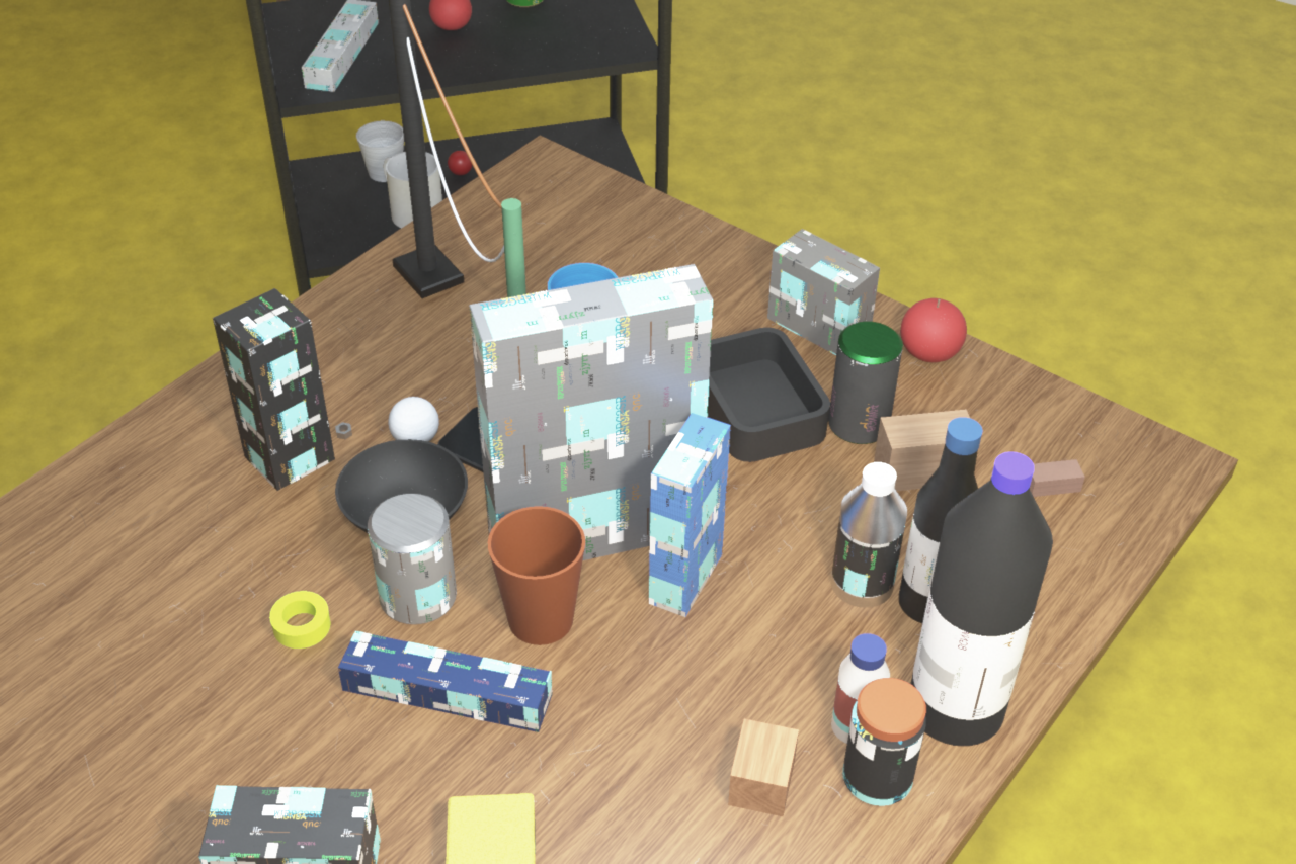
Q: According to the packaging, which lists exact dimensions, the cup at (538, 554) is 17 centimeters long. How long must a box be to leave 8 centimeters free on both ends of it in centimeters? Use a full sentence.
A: It works out to 33 centimeters.
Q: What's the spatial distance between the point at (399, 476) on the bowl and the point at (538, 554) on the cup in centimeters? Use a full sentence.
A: Measured point to point, the point at (399, 476) on the bowl and the point at (538, 554) on the cup are 28 centimeters apart.
